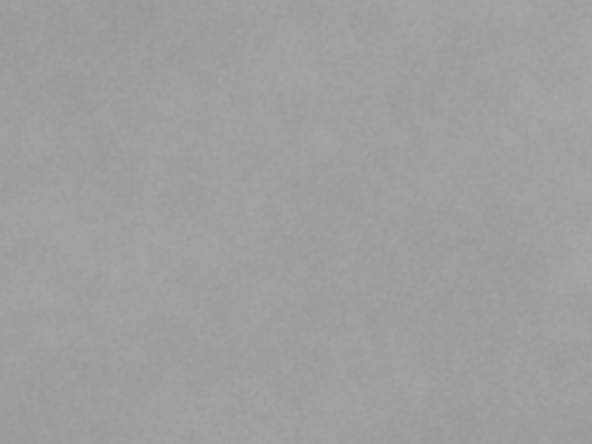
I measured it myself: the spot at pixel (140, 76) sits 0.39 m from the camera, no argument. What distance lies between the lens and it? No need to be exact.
0.39 m
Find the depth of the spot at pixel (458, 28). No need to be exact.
approx. 0.39 m
